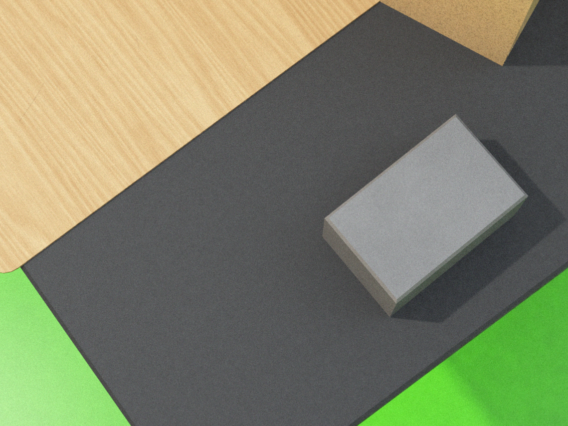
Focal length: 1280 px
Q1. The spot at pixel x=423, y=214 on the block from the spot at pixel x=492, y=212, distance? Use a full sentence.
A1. The 3D distance between the spot at pixel x=423, y=214 on the block and the spot at pixel x=492, y=212 comes to 32mm.

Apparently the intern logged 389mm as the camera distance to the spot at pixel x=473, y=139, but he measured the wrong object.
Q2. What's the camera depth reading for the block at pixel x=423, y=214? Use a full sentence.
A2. The range from the camera to the block at pixel x=423, y=214 is 578mm.

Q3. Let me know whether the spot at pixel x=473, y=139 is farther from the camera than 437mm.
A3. Yes

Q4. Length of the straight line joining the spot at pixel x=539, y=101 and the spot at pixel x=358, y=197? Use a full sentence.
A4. The 3D distance between the spot at pixel x=539, y=101 and the spot at pixel x=358, y=197 comes to 117mm.

